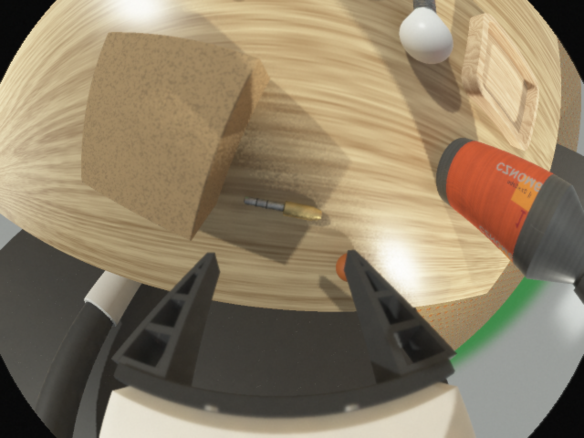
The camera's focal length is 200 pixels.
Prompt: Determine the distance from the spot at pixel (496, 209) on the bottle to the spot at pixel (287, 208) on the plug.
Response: approximately 14.3 cm

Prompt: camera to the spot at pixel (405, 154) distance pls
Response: approximately 13.1 cm

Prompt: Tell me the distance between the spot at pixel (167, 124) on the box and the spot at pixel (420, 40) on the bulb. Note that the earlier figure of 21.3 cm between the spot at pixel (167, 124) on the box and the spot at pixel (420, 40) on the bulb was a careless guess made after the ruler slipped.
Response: approximately 14.7 cm

